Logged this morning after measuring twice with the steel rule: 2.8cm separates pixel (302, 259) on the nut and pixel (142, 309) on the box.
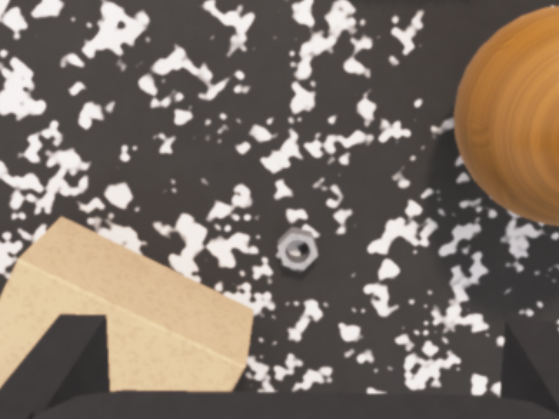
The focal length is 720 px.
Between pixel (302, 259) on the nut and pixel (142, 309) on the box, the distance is 2.8cm.
